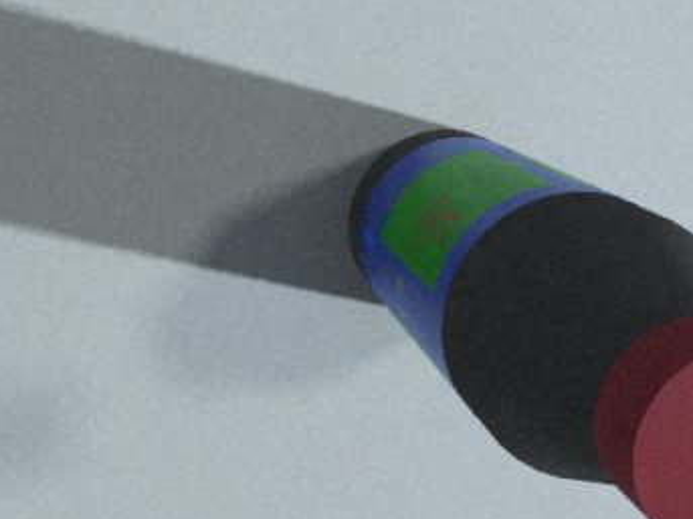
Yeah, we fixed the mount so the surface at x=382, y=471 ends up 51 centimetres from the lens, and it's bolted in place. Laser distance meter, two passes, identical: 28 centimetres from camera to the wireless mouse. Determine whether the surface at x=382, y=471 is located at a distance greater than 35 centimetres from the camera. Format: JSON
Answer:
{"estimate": true}
